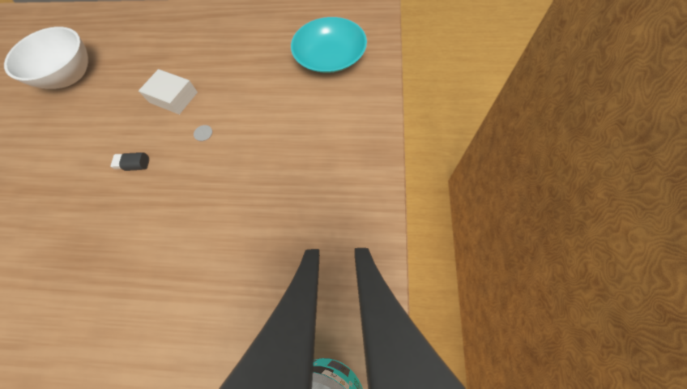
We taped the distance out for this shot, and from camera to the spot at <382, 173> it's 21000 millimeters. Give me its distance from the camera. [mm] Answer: About 361 millimeters, going by the photo. Is 21000 millimeters a typo?
